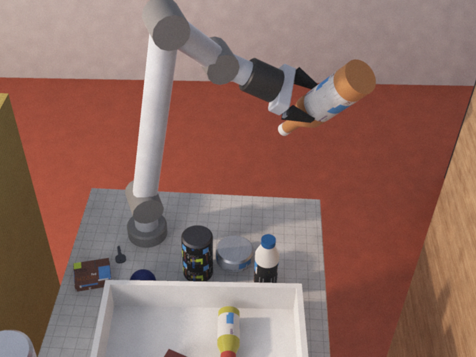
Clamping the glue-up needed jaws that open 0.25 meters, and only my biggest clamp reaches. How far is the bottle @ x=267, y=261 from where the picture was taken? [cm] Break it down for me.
True size ≈ 4.9 cm
Opposite edges: (255, 257), (278, 259)
Size in the image = √((278 - 255)² + (259 - 257)²) = 23 px
Focal length ≈ 630 px
Depth = focal length · true size / size in the image = 630 · 4.9 / 23 = 134.2 cm
